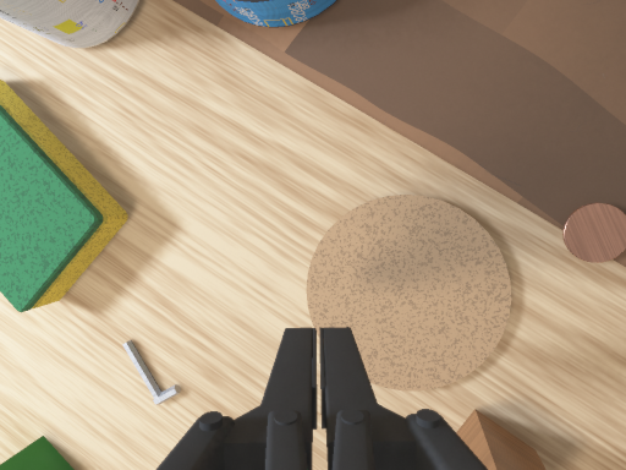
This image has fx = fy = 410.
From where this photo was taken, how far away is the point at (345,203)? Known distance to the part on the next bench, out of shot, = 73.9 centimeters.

19.8 centimeters.

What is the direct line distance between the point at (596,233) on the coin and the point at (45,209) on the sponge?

25.4 centimeters.

